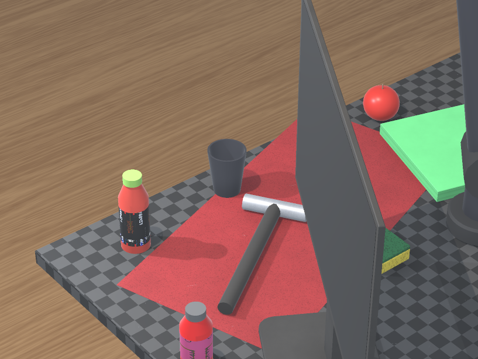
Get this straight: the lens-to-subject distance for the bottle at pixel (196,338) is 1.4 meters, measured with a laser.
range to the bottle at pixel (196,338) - 1.4 meters.
